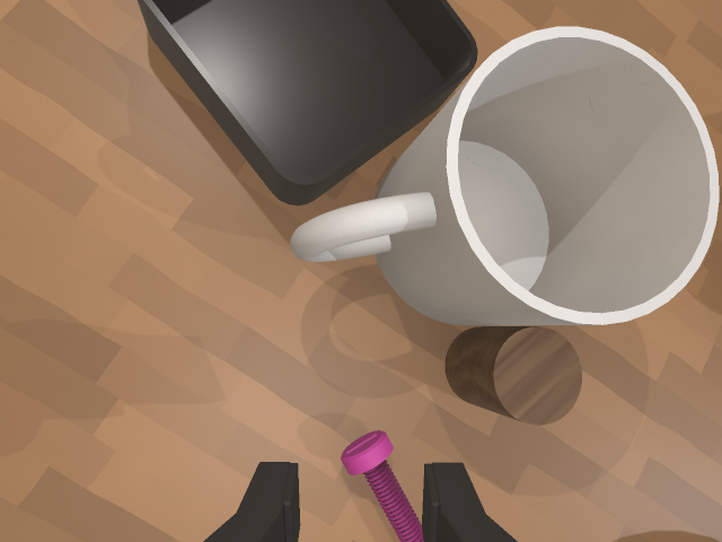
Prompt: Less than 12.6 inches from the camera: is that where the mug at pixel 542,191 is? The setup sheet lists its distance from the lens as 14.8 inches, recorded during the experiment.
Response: nope

